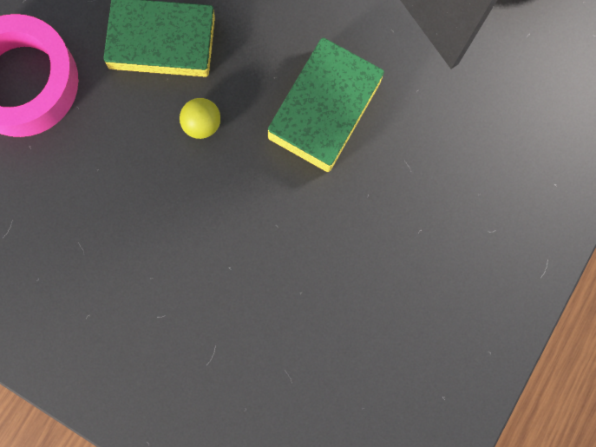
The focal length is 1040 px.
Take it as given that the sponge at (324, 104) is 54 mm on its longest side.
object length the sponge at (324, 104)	54 mm
